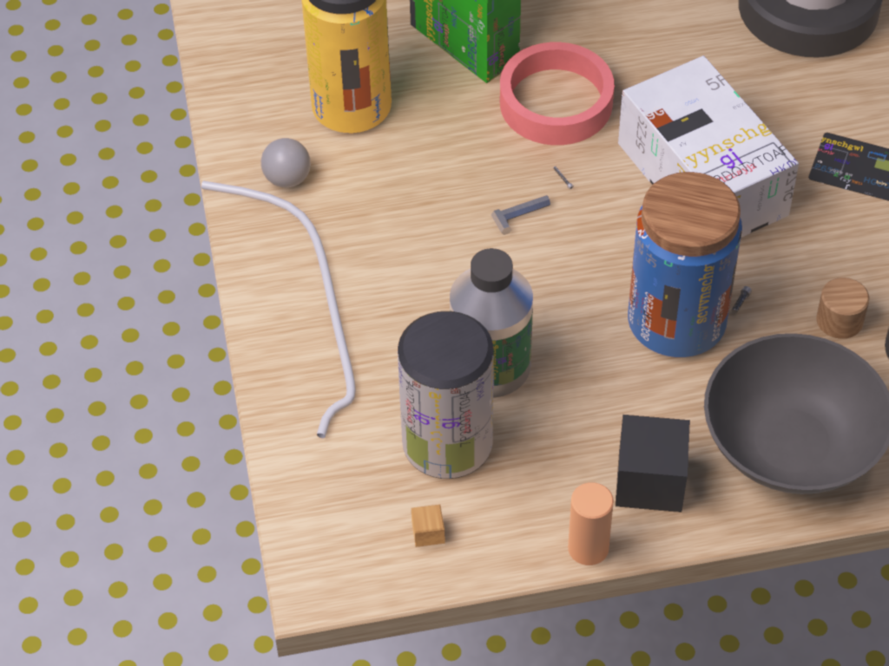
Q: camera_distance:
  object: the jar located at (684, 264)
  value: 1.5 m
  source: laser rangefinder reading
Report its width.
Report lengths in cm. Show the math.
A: Depth ≈ 150.0 cm (given)
Edges: (633, 257), (734, 271)
Span in pixels = √((734 - 633)² + (271 - 257)²) = 102 px
Focal length ≈ 2070 px
Physical span = depth × span in pixels / focal length = 150.0 × 102 / 2070 = 7.4 cm
